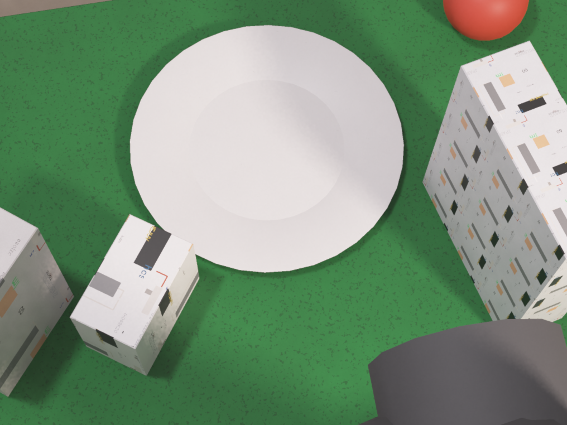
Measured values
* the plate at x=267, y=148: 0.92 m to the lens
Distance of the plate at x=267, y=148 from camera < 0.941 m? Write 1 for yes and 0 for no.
1
